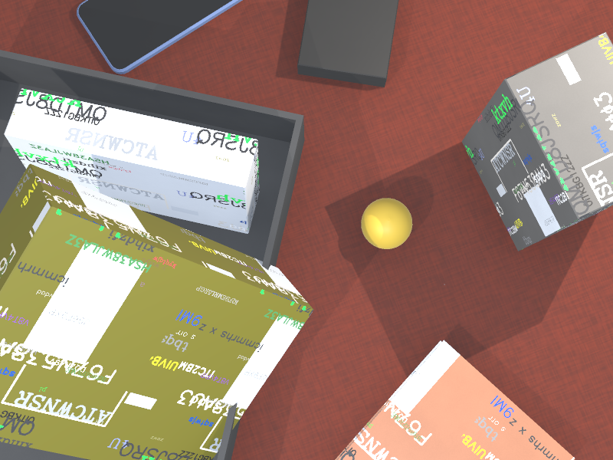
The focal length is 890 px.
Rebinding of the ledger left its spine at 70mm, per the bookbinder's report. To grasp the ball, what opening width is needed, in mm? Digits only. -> 39
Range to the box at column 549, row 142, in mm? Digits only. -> 553
